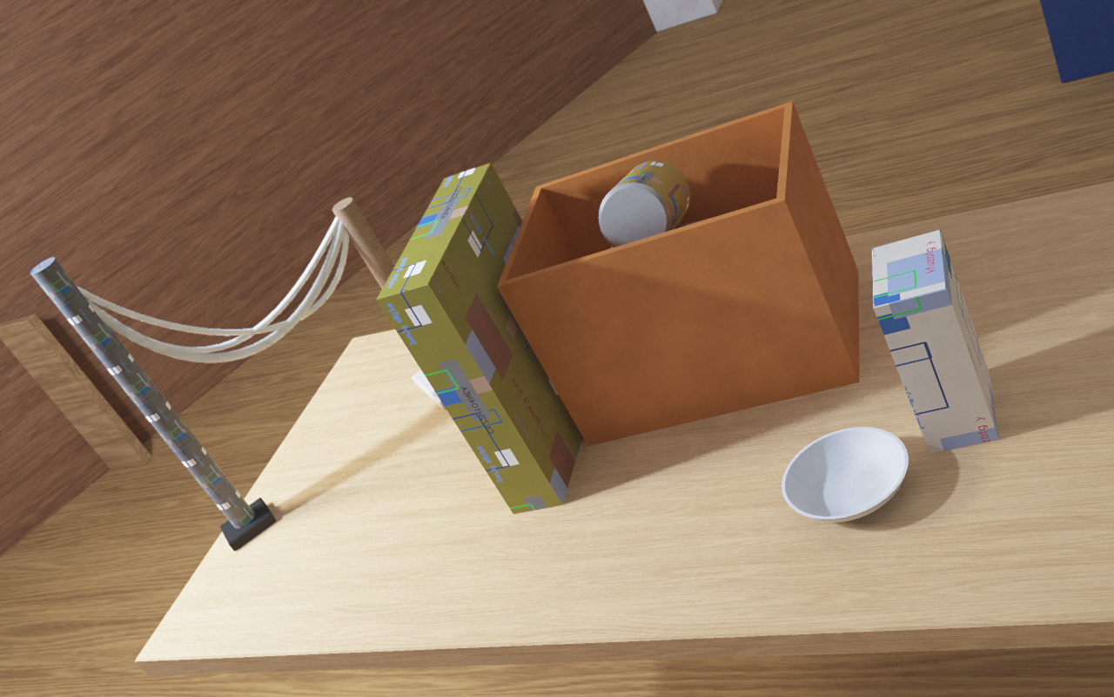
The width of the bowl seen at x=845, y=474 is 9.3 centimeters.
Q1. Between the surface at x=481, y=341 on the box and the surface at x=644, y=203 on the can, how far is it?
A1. 17 centimeters.

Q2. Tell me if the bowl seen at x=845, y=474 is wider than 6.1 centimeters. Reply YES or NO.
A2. YES.

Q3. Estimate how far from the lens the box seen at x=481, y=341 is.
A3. 98.2 centimeters.

